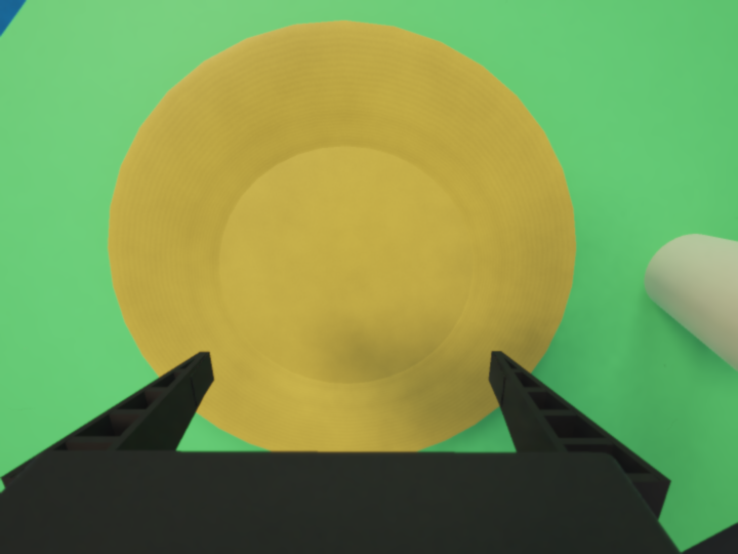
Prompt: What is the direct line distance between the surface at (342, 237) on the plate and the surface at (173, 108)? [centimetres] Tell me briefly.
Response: Around 10.5 centimetres.

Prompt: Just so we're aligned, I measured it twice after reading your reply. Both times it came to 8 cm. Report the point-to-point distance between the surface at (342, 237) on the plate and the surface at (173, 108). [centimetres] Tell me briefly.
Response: You said it's 8 centimetres.

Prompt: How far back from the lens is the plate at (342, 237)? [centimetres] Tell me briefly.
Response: It's 17.9 centimetres away.

